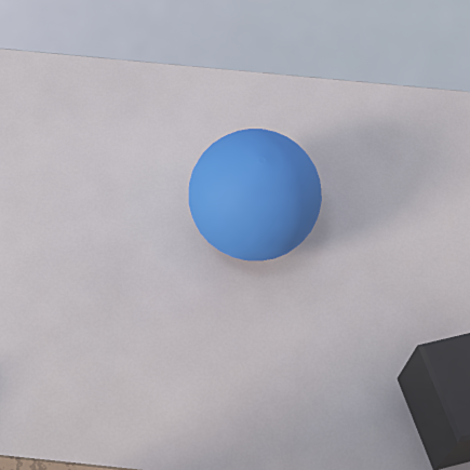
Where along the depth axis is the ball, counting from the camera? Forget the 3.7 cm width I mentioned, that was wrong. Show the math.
Physical size ≈ 4.1 cm
Edges: (208, 148), (301, 241)
Apparent size = √((301 - 208)² + (241 - 148)²) = 132 px
Focal length ≈ 1120 px
Depth = focal length × physical size / apparent size = 1120 × 4.1 / 132 = 34.8 cm
